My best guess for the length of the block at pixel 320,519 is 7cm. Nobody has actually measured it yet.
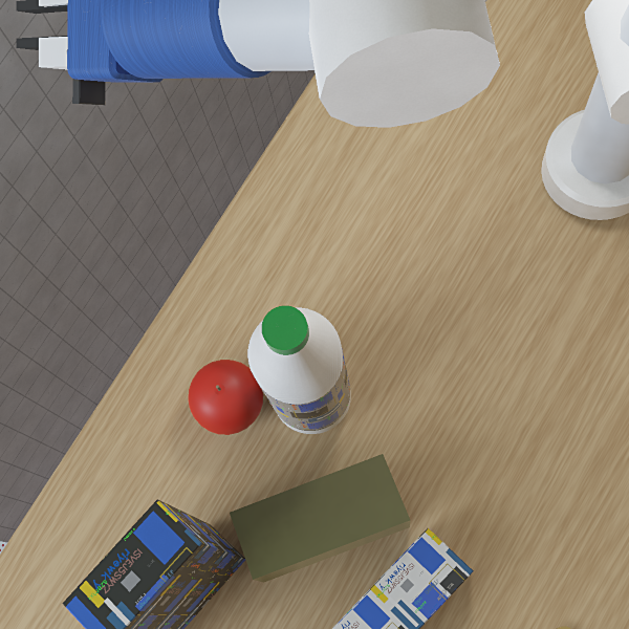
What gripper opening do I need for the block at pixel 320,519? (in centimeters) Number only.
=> 5.6
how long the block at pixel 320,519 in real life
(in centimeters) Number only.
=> 12.4
